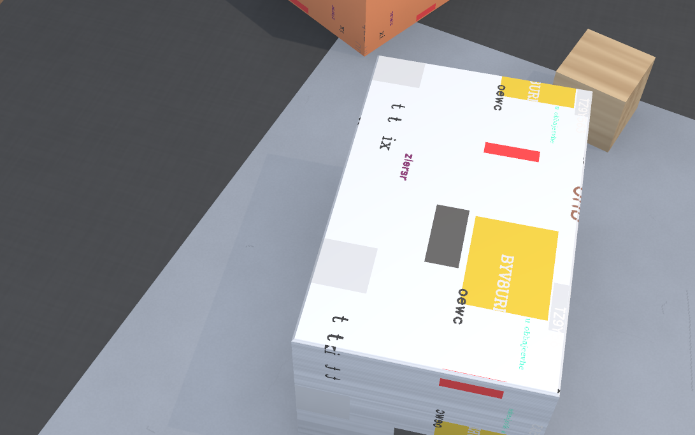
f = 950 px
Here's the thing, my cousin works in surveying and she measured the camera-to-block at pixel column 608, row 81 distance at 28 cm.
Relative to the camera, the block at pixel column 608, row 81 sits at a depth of 28 cm.
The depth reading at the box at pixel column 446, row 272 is 20.8 cm.
